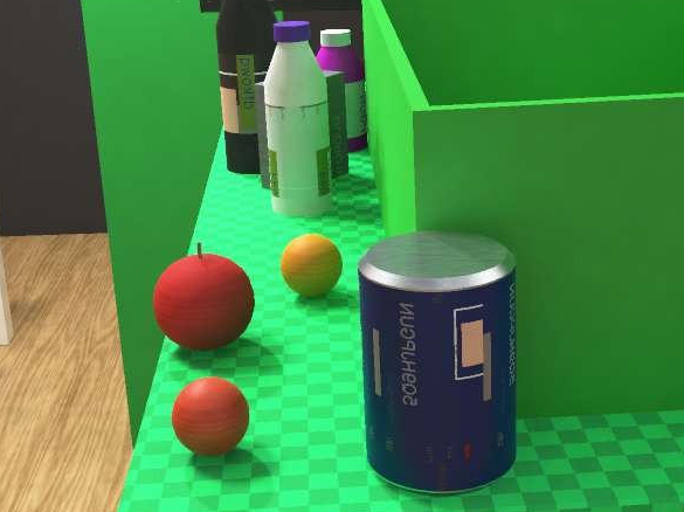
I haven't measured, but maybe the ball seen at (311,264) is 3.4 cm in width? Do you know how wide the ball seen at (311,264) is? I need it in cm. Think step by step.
Depth ≈ 77.4 cm
Endpoints: (281, 265), (342, 265)
Size in the image = 342 - 281 = 61 px
Focal length ≈ 1150 px
Actual size = depth × size in the image / focal length = 77.4 × 61 / 1150 = 4.1 cm
